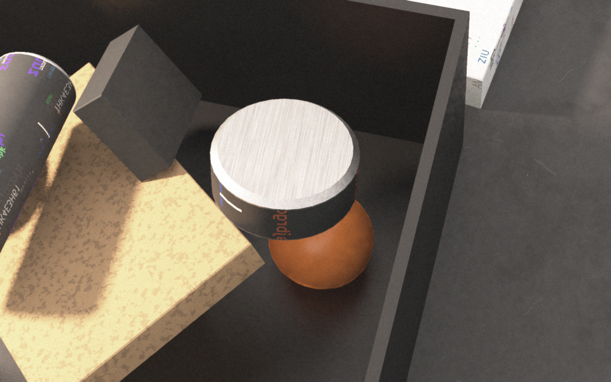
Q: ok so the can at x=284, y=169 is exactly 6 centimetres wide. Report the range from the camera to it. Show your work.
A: Real span = 6.0 cm (given)
Edge pixels: (211, 169), (358, 169)
Span in the image = 358 - 211 = 147 px
Focal length: about 1360 px
Distance = focal length * real span / span in the image = 1360 * 6.0 / 147 = 55.5 cm
